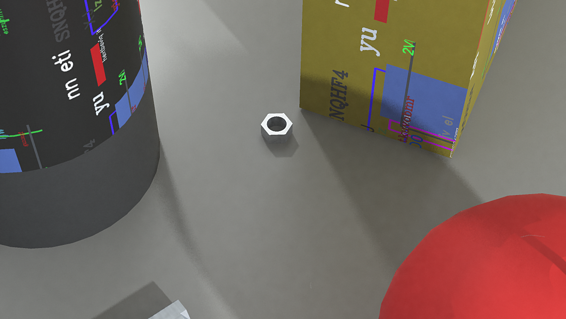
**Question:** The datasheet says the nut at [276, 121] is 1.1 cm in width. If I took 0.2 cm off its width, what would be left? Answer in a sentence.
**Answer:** It works out to 0.9 cm.

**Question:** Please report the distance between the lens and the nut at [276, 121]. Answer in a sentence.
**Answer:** The camera sees the nut at [276, 121] at a depth of 34.2 cm.

